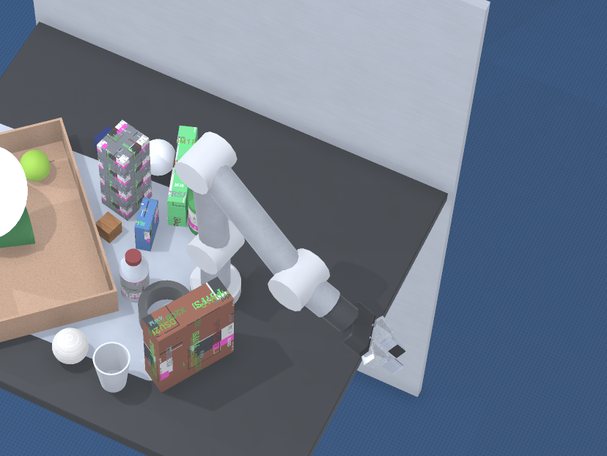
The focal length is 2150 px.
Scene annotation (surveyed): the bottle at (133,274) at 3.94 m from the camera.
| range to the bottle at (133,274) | 3.94 m |
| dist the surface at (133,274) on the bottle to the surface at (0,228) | 0.27 m |
